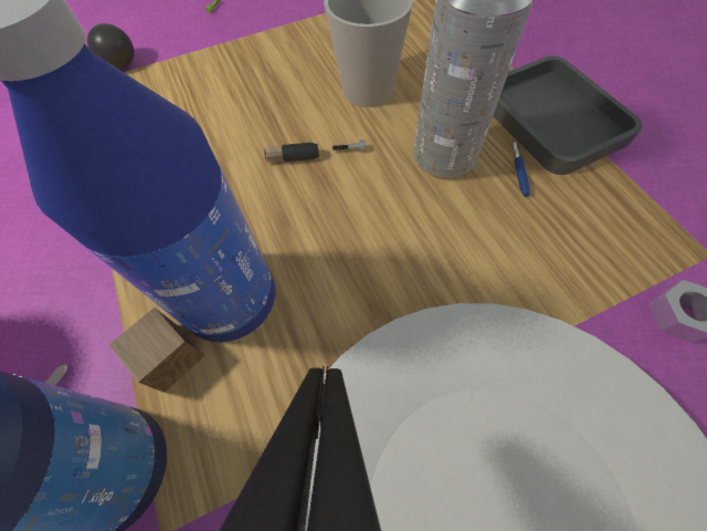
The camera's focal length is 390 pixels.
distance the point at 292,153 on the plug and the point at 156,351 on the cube 183 mm
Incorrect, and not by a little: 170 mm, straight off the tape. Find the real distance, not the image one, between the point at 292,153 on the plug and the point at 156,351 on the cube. 170 mm
